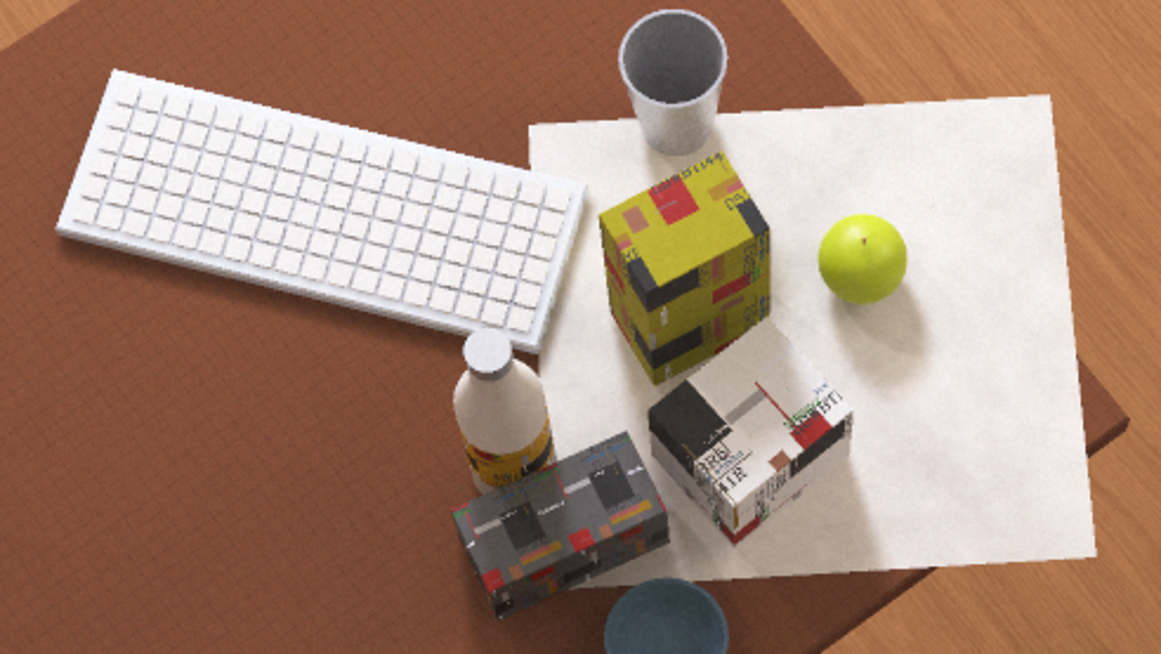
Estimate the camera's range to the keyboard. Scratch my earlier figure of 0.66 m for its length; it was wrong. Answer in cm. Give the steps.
True size ≈ 35.5 cm
Opposite edges: (85, 151), (562, 269)
Size in the image = √((562 − 85)² + (269 − 151)²) = 491 px
Focal length ≈ 3160 px
Depth = focal length × true size / size in the image = 3160 × 35.5 / 491 = 228.5 cm
